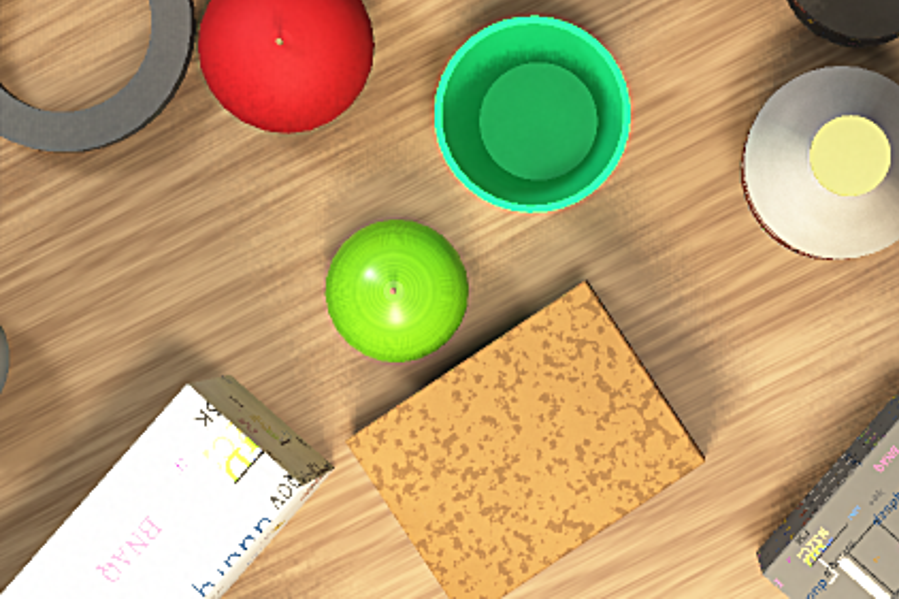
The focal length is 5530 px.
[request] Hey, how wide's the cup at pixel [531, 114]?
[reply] Roughly 0.08m
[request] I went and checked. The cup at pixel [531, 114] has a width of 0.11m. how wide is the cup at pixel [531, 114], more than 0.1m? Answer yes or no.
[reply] Yes
